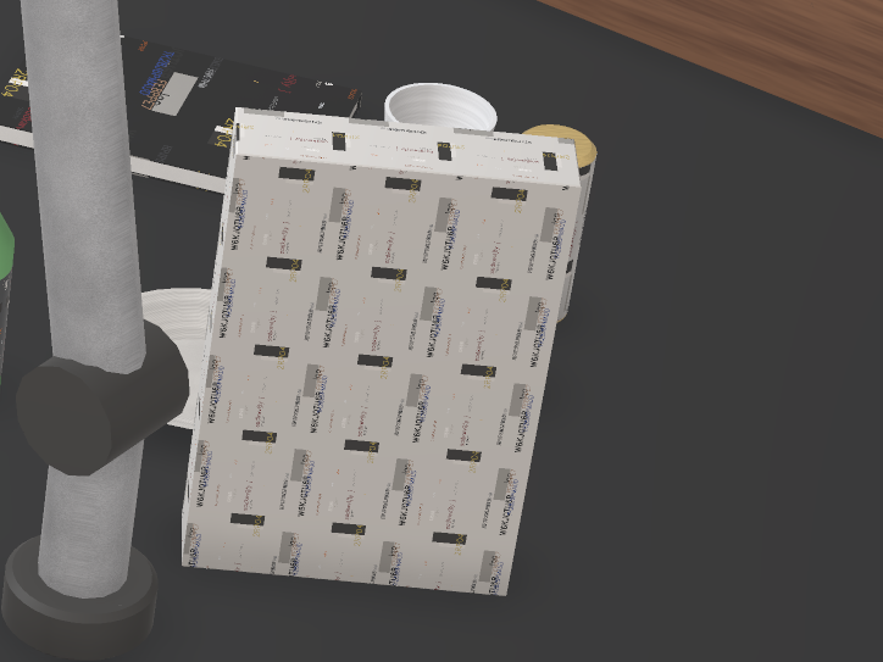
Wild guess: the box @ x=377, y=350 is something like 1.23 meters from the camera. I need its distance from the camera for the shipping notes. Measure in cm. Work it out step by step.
Real size ≈ 20.5 cm
Opposite edges: (206, 329), (547, 374)
Size in pixels = √((547 − 206)² + (374 − 329)²) = 344 px
Focal length ≈ 4170 px
Distance = focal length × real size / size in pixels = 4170 × 20.5 / 344 = 248.5 cm
